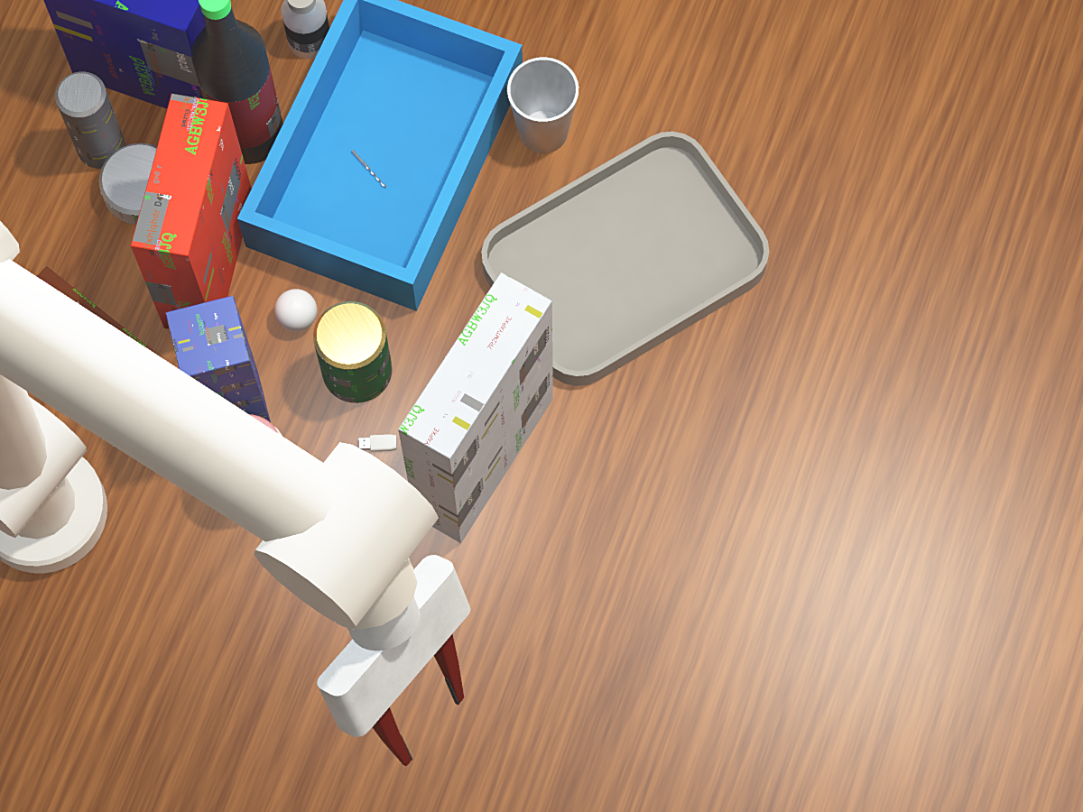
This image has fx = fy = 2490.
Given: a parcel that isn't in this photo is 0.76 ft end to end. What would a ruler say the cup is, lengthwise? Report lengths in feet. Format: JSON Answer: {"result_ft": 0.3}
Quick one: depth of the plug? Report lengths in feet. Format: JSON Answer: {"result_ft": 8.5}
